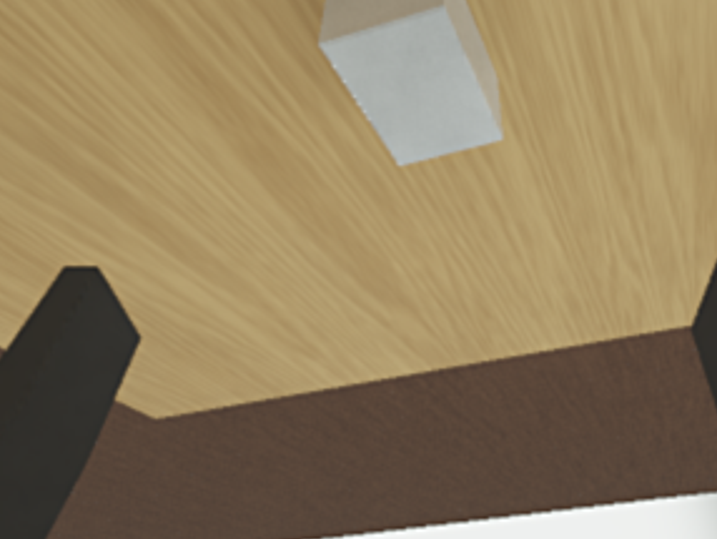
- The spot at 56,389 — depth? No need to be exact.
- Roughly 11 cm
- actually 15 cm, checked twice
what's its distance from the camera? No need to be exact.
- 15 cm
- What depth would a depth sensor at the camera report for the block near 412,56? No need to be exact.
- Roughly 19 cm
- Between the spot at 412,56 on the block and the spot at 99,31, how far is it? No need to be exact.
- Roughly 12 cm
